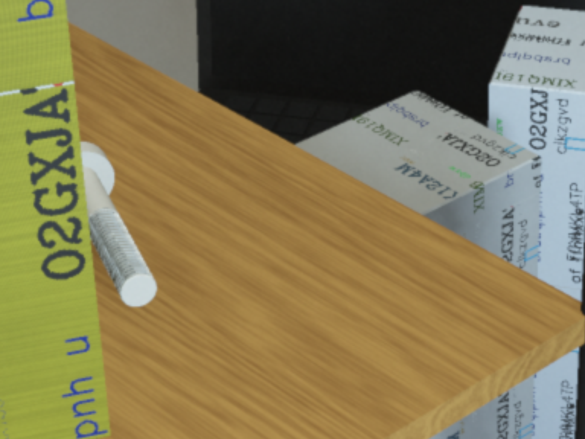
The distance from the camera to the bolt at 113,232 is 67 centimeters.
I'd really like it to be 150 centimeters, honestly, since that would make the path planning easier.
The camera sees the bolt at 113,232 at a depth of 67 centimeters.
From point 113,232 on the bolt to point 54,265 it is 10 centimeters.
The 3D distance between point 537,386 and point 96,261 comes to 33 centimeters.
